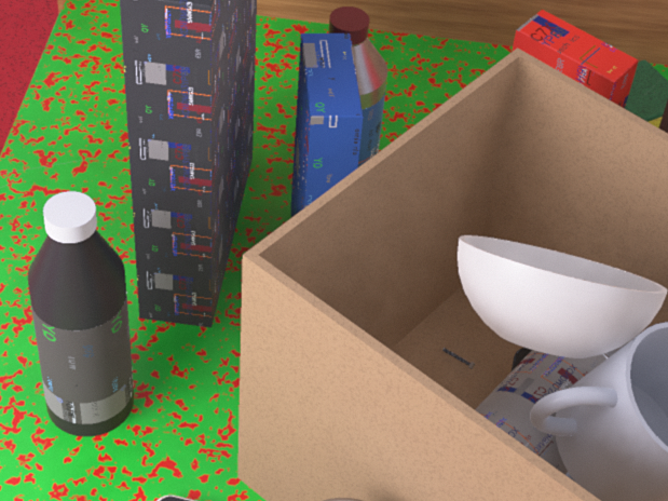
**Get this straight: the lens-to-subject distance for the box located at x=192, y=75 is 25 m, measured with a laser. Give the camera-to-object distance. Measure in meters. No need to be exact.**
I think there's been a mix-up: it looks like 0.81 m, not 25 m.

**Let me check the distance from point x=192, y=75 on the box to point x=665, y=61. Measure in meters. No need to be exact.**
I'd say 0.58 m.

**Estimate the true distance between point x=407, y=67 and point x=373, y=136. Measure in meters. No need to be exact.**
Roughly 0.17 m.

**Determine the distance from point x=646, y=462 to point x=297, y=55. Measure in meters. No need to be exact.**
~0.6 m

